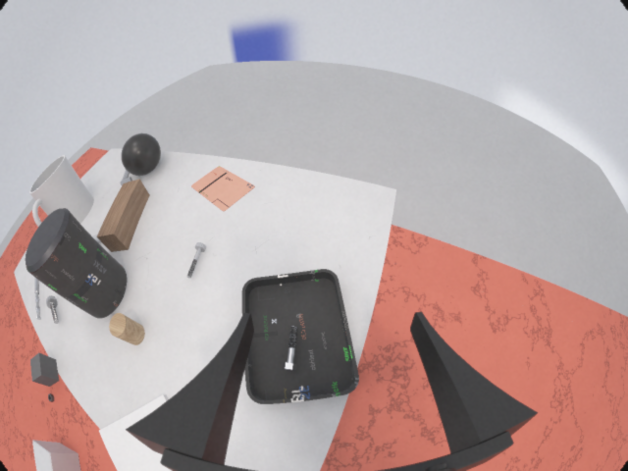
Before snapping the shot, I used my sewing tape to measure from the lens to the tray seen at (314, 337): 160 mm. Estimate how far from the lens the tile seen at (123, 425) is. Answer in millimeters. approximately 103 mm
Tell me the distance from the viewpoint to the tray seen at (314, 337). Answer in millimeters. 160 mm
